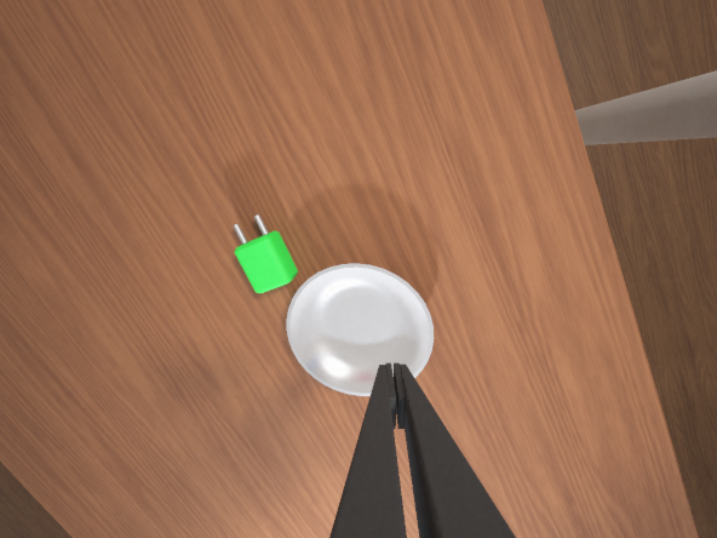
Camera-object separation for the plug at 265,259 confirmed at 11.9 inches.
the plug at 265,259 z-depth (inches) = 11.9
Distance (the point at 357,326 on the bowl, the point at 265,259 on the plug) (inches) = 4.4
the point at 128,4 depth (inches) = 11.1
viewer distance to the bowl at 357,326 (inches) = 13.3
